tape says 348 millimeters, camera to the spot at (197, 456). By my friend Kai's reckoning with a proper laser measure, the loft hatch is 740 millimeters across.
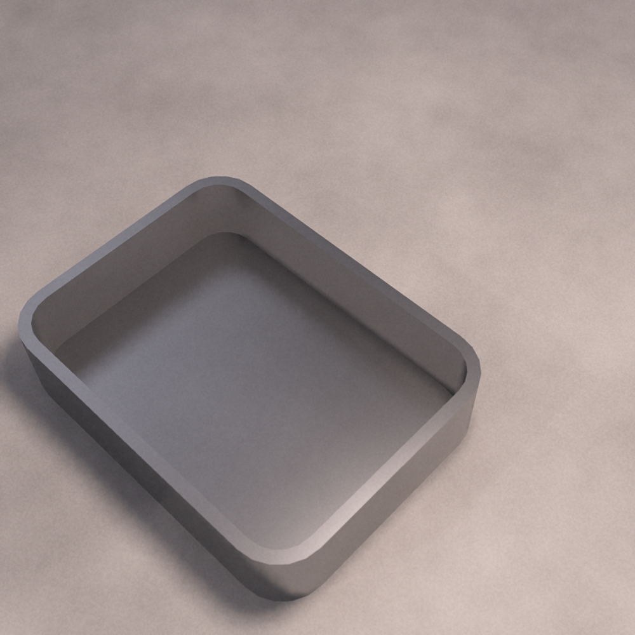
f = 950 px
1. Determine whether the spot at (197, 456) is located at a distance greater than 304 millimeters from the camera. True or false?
true
